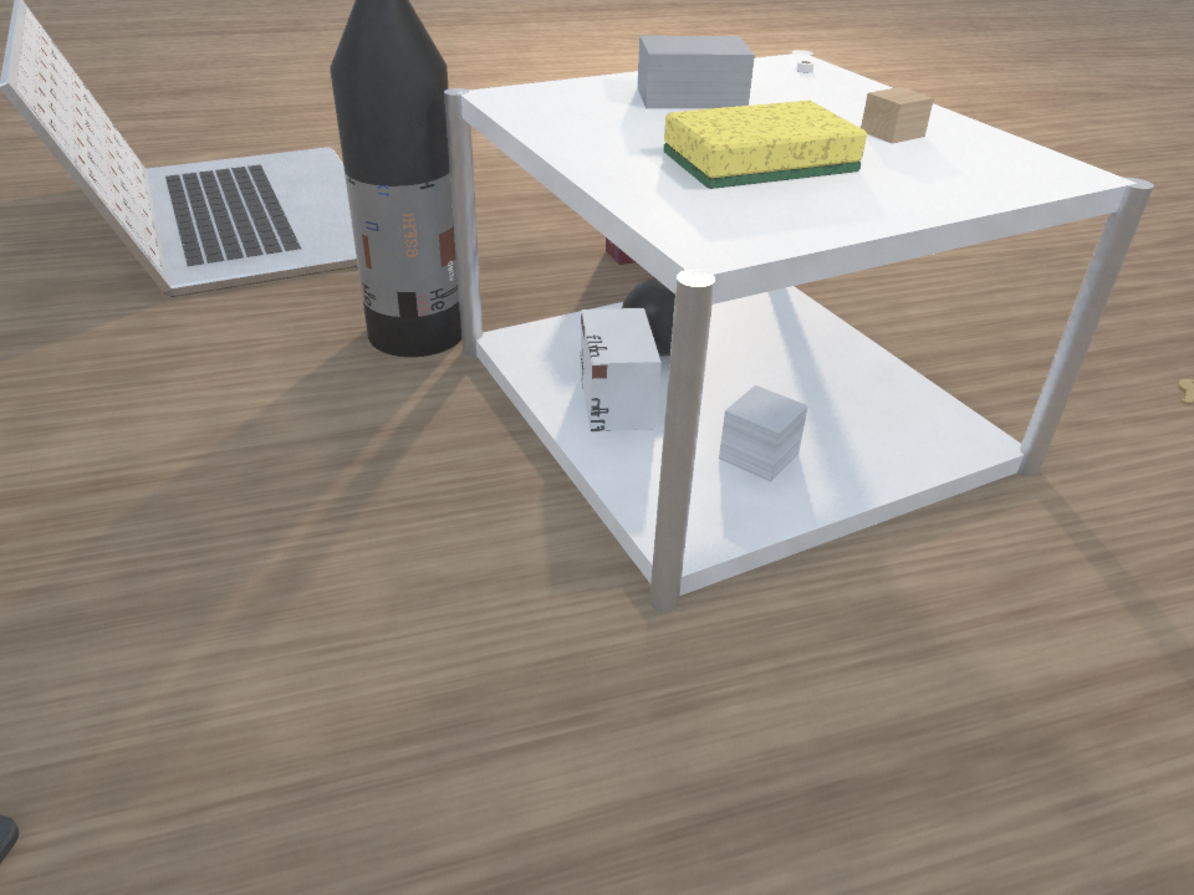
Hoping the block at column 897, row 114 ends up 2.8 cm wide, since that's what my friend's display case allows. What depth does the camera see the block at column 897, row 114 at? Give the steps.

Physical size ≈ 4.3 cm
Endpoints: (865, 108), (928, 122)
Size in pixels = √((928 − 865)² + (122 − 108)²) = 65 px
Focal length ≈ 920 px
Depth = focal length × physical size ÷ size in pixels = 920 × 4.3 ÷ 65 = 60.9 cm
